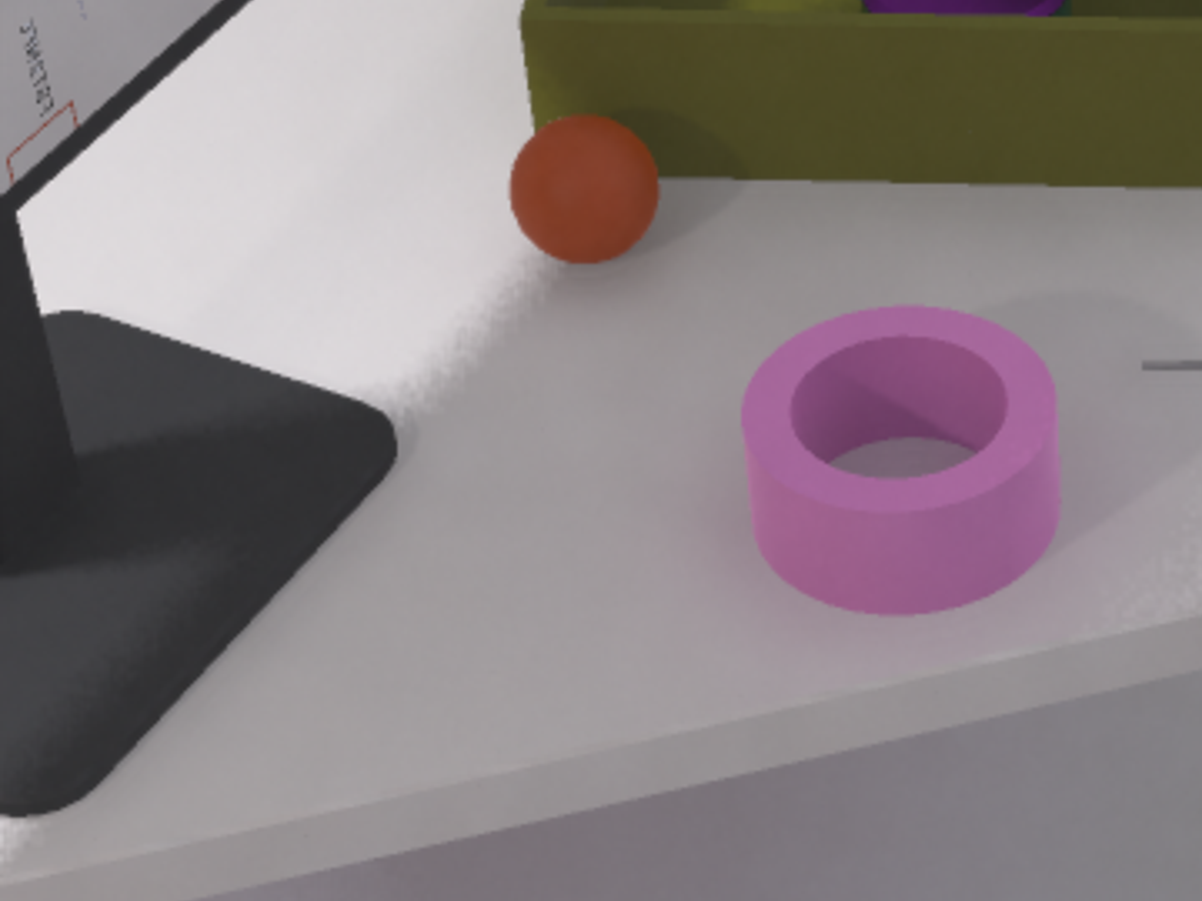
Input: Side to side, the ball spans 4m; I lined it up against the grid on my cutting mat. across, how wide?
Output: About 0.05m, going by the photo. Is 4m a typo?
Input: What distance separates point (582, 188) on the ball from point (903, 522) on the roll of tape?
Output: Roughly 0.22m
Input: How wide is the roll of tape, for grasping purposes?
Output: Roughly 0.11m
